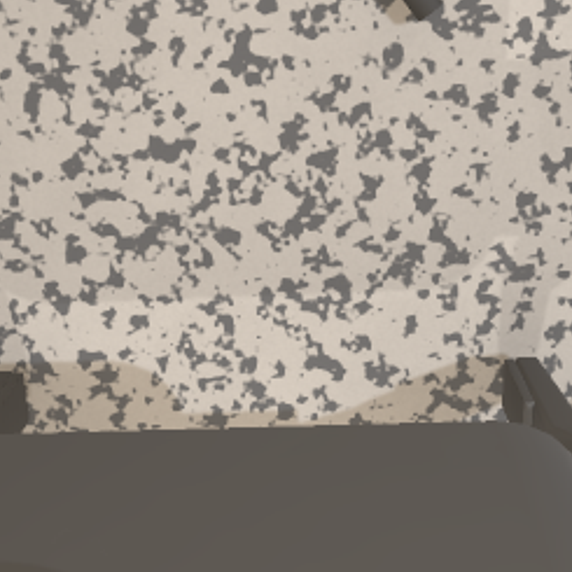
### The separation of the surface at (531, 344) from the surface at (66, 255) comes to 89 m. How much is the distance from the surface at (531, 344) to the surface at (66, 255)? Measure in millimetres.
Roughly 89 mm. The 89 m figure must have the wrong number or unit.

